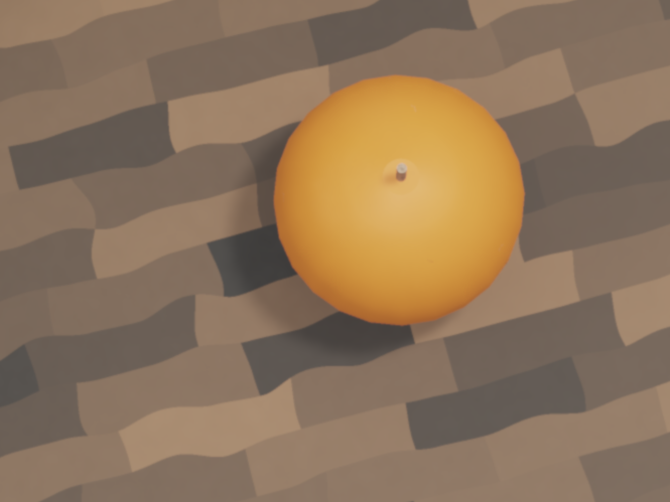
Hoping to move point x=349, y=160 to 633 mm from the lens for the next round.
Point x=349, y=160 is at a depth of 797 mm.
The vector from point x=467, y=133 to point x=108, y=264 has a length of 107 mm.
